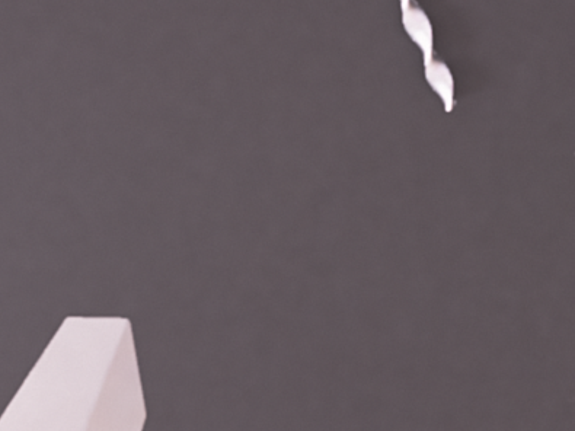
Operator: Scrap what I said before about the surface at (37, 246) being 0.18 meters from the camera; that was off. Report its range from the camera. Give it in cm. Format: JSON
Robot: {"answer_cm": 18.8}
